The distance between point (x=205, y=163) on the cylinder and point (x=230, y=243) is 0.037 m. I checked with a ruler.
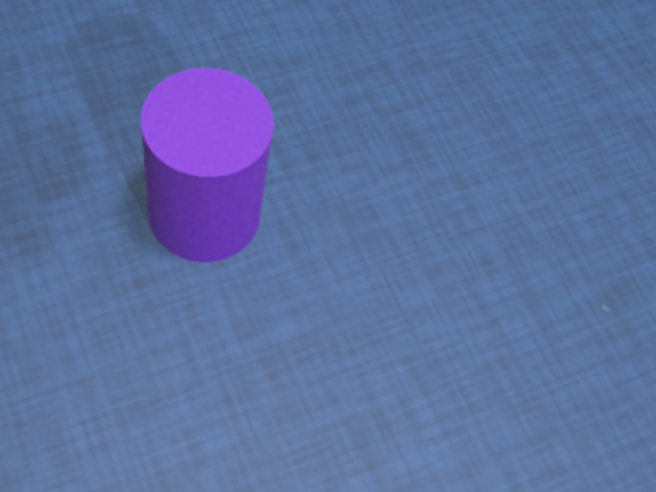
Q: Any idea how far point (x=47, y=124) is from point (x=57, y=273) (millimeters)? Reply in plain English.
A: 51 millimeters
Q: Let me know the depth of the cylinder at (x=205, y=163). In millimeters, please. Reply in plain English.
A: Depth: 216 millimeters.
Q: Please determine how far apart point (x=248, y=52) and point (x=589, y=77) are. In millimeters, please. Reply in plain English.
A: 113 millimeters
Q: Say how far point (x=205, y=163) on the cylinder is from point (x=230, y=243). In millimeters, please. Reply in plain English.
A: Straight line: 37 millimeters.
